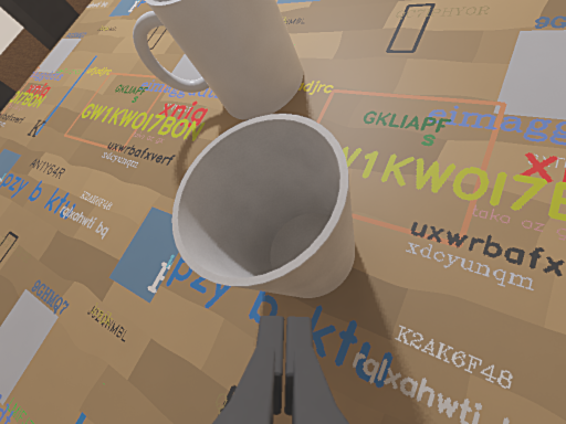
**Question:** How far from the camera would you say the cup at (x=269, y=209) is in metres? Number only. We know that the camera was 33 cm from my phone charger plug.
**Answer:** 0.197

